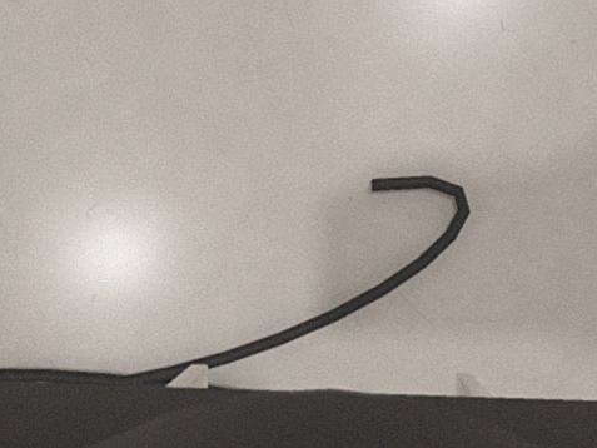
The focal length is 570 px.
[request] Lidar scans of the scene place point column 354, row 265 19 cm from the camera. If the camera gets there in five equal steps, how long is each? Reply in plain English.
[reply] That comes to 3.8 cm.
